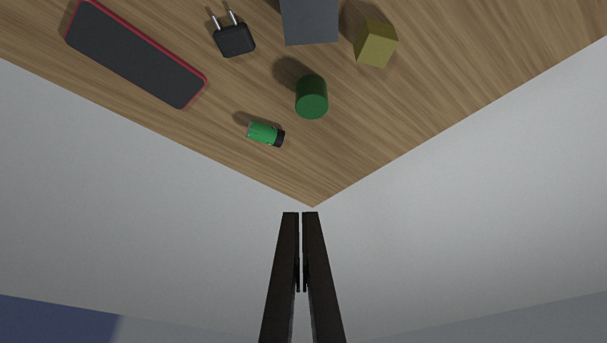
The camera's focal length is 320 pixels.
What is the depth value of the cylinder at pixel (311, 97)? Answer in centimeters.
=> 36.9
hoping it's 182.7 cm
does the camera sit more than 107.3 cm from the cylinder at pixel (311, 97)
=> No
